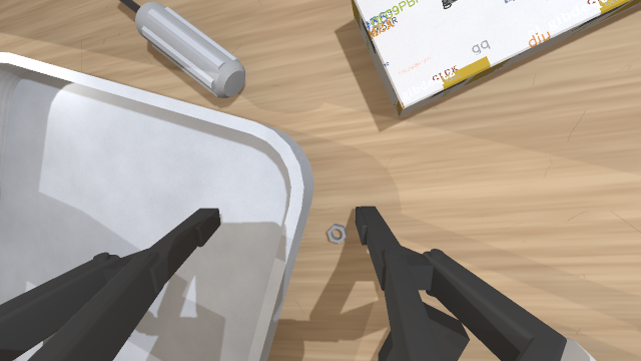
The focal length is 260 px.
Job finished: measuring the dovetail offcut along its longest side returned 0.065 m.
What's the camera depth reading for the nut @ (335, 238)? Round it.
0.15 m
